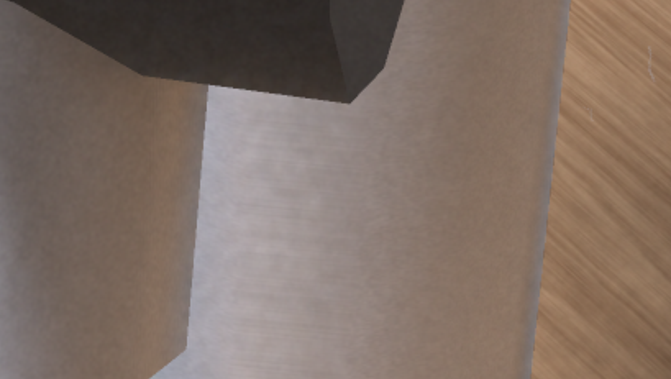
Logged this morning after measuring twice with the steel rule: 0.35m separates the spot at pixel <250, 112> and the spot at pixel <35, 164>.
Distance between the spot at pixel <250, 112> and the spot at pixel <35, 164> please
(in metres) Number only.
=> 0.35
